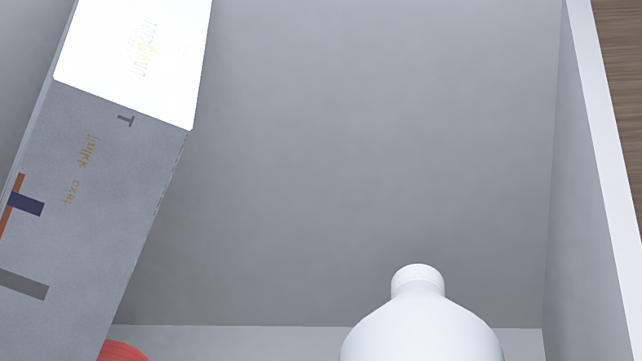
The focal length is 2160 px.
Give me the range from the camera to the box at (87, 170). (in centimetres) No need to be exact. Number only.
86
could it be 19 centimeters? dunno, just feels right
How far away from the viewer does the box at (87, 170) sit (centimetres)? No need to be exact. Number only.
86
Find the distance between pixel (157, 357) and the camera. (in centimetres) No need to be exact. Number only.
121
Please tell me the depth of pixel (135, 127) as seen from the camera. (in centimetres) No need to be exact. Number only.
85
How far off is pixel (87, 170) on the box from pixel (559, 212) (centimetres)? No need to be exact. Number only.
36
